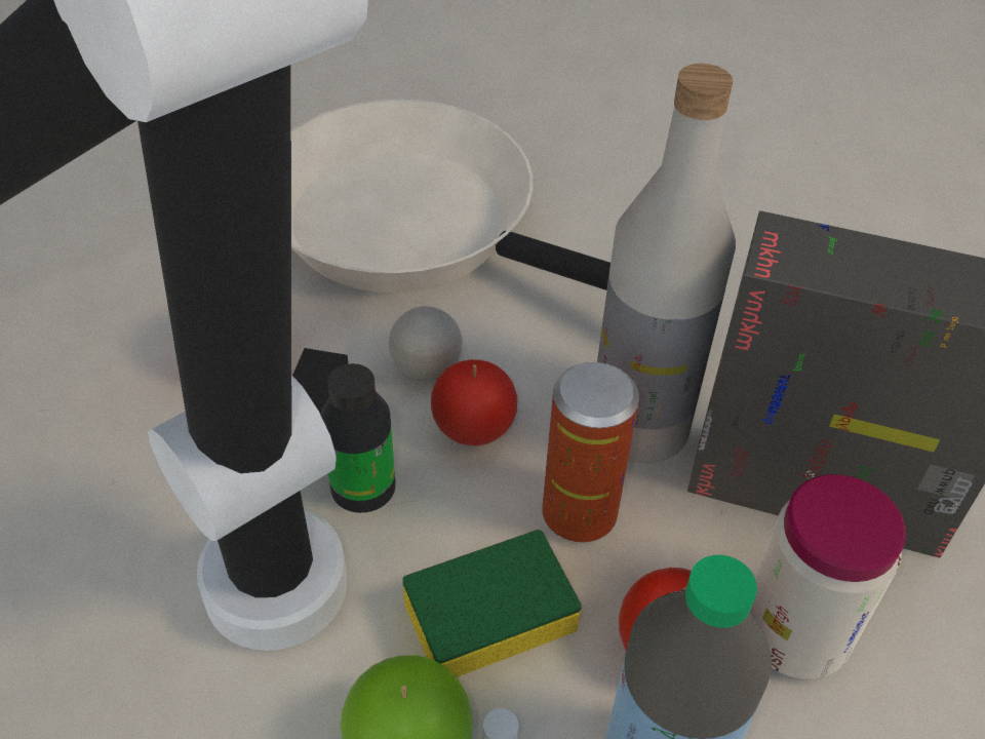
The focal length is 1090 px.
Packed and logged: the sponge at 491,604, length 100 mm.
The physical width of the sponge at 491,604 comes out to 68 mm.
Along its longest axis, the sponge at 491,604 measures 100 mm.
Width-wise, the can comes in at 50 mm.
